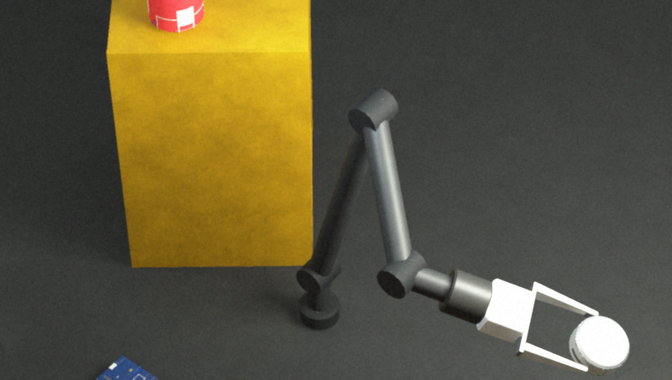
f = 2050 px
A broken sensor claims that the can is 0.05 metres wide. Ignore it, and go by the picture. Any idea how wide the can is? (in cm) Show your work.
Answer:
Distance from the camera ≈ 300.5 cm
Edges: (578, 325), (619, 366)
Size in the image = √((619 − 578)² + (366 − 325)²) = 58 px
Actual size = distance from the camera × size in the image ÷ focal length = 300.5 × 58 ÷ 2050 = 8.5 cm
